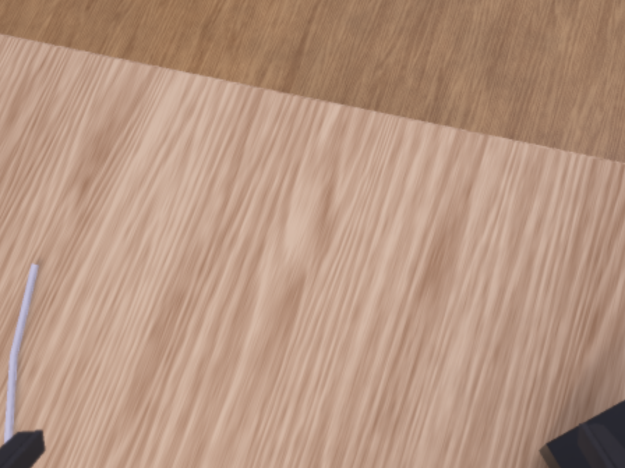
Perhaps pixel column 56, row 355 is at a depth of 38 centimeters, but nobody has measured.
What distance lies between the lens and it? Approx. 29.4 centimeters
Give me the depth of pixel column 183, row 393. Approx. 27.6 centimeters
